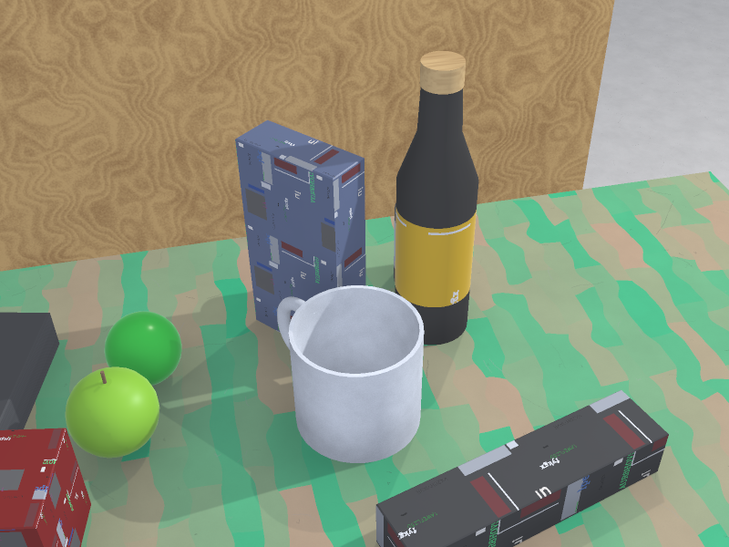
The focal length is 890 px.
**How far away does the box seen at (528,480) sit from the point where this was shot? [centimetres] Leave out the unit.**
55.7

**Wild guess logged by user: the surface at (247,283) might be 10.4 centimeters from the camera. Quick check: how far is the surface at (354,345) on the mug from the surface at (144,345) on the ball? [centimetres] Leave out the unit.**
15.5

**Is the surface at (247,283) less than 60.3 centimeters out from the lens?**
No.

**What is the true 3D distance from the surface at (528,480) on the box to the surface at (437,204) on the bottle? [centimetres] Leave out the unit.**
19.8

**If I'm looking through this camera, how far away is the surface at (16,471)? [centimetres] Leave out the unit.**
52

